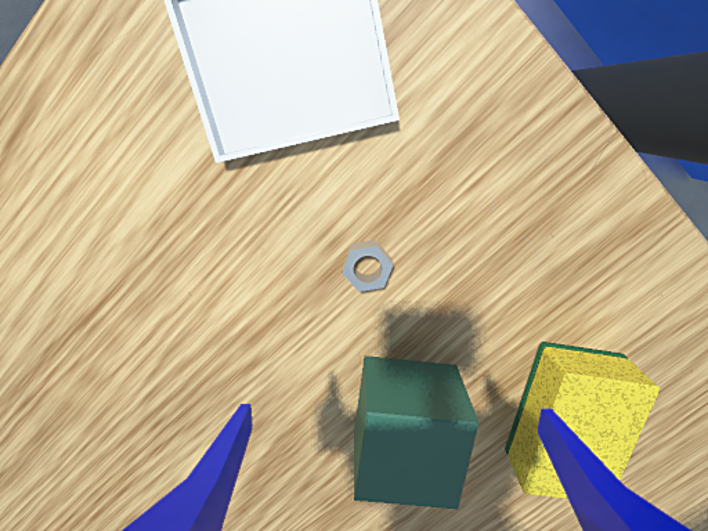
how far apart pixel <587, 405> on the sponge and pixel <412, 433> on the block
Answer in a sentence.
Taking depth into account, pixel <587, 405> on the sponge and pixel <412, 433> on the block are 0.1 metres apart.
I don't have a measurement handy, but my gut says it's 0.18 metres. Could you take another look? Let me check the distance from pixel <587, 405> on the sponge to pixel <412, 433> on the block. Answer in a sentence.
Between pixel <587, 405> on the sponge and pixel <412, 433> on the block, the distance is 0.1 metres.
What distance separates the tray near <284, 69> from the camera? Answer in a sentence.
The distance from the camera to the tray near <284, 69> is 0.24 metres.
